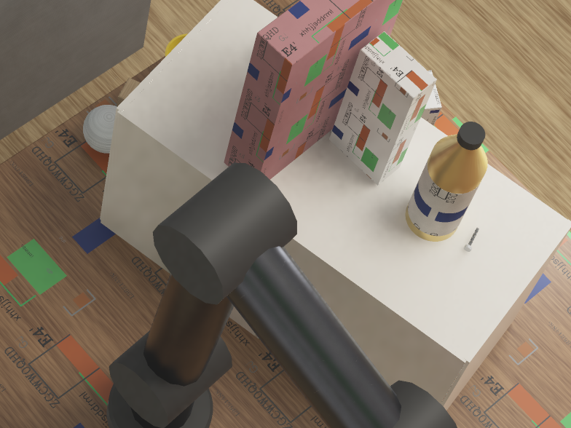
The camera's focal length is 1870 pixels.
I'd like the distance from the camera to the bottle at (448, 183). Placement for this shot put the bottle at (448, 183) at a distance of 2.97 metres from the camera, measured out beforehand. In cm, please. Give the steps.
Depth = 297.0 cm (your figure)
No estimate is needed, so the answer is 297.0 cm.
